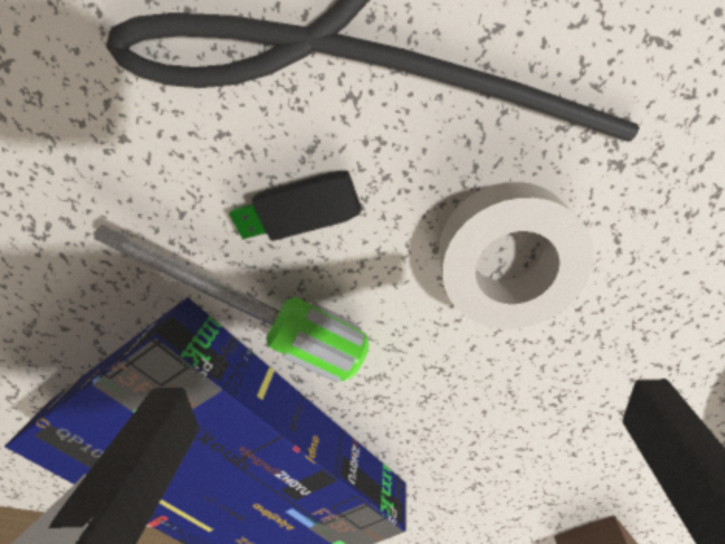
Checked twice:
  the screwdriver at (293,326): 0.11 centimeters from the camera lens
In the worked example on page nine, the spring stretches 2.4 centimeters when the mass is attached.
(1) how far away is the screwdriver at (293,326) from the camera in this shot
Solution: Roughly 16.7 centimeters. The 0.11 centimeters figure must have the wrong number or unit.
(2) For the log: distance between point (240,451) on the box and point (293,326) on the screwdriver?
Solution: 7.6 centimeters
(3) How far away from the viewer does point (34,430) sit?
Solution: 20 centimeters
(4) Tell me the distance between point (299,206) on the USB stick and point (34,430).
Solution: 16.5 centimeters
